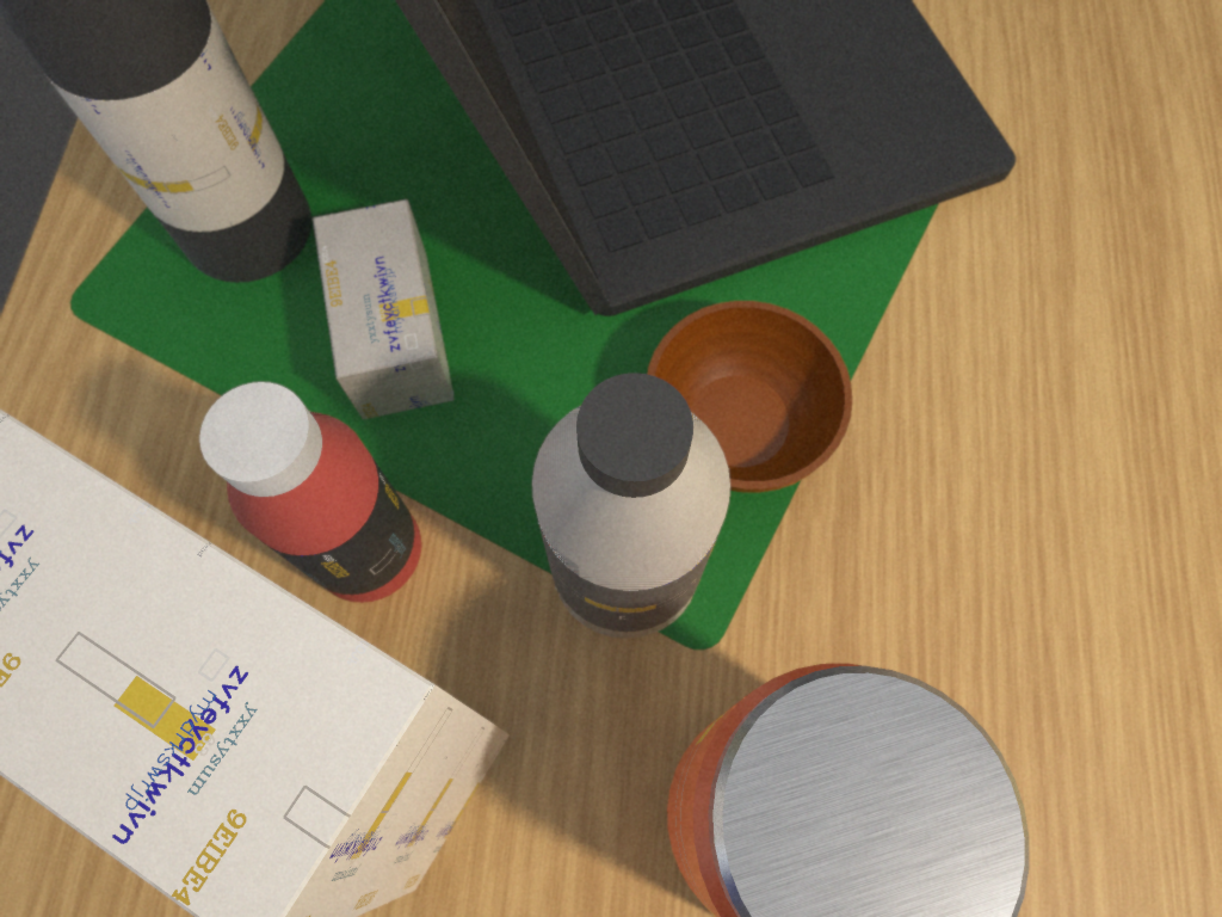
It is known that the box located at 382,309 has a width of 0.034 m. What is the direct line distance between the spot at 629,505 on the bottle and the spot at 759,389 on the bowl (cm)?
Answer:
13.3 cm
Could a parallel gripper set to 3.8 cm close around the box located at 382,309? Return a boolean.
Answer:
True
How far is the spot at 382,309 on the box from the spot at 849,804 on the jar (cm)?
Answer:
20.6 cm
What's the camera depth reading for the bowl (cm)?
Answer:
32.1 cm
